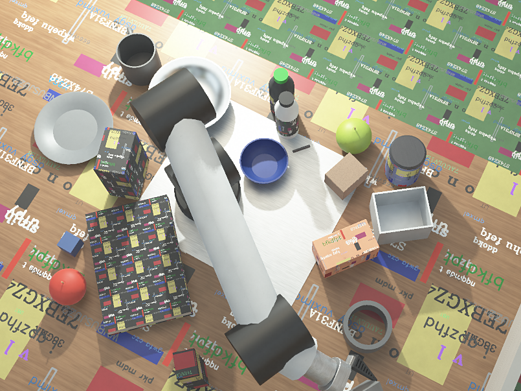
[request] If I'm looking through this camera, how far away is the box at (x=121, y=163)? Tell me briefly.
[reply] The range from the camera to the box at (x=121, y=163) is 1.59m.
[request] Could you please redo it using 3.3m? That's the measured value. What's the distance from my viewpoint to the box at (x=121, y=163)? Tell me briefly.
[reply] The z-distance from the camera to the box at (x=121, y=163) is 3.3m.
